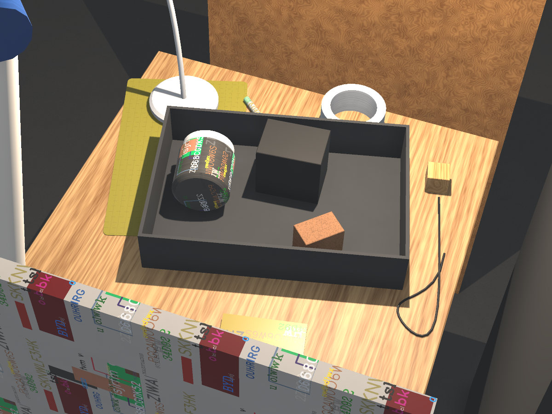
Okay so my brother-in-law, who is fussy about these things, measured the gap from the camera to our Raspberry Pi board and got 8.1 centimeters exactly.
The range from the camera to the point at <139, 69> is 283 centimeters.
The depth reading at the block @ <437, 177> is 150 centimeters.
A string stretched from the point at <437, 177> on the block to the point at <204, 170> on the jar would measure 36 centimeters.
